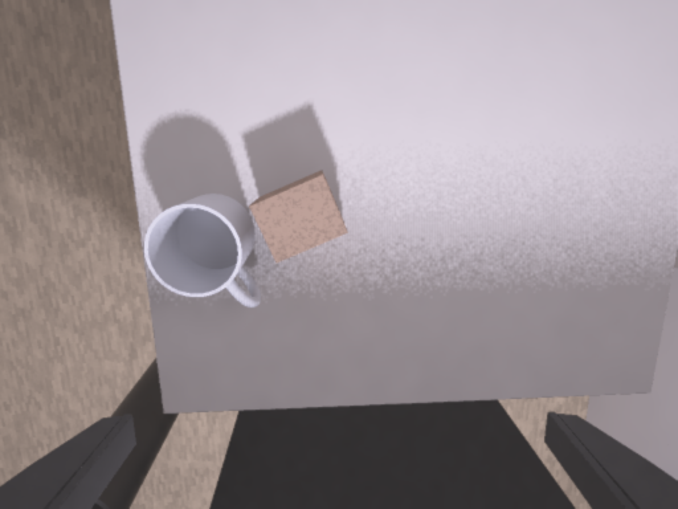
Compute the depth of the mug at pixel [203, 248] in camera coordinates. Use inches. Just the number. 17.1
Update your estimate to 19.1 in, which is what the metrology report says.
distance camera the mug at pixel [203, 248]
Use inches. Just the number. 19.1
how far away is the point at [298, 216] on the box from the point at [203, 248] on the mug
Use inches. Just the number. 5.5
